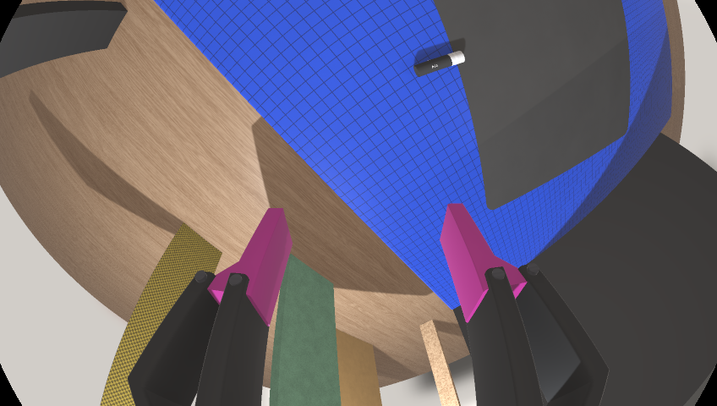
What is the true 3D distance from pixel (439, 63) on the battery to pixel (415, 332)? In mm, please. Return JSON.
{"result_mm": 2822}
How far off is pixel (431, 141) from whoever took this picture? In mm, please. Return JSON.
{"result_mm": 214}
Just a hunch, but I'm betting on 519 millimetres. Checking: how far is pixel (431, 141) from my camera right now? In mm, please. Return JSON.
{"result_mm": 214}
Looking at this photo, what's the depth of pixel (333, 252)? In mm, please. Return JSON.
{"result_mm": 1581}
